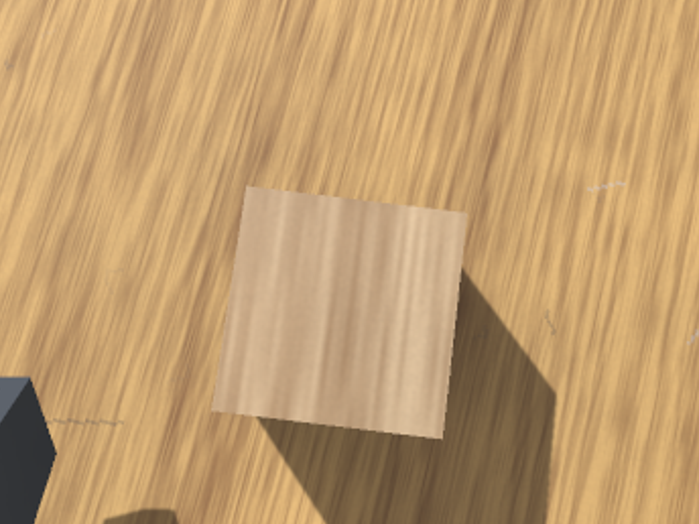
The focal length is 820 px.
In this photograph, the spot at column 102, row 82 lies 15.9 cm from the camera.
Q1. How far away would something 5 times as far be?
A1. That comes to 79.5 cm.

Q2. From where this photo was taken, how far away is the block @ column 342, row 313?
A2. 11.8 cm from the camera.

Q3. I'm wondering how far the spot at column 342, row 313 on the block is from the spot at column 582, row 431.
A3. I get 5.6 cm.

